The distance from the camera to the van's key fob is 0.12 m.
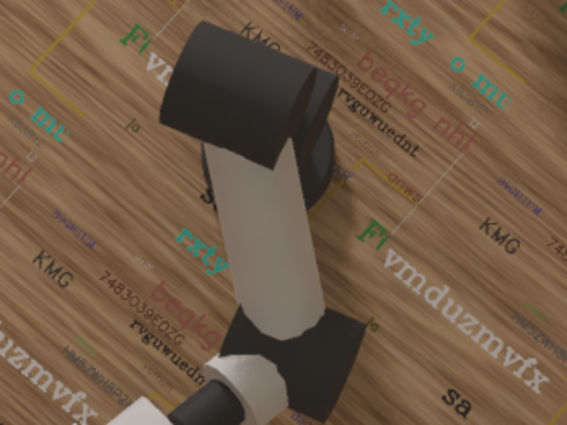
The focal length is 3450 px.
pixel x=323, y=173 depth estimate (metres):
3.24
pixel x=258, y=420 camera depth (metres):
2.99
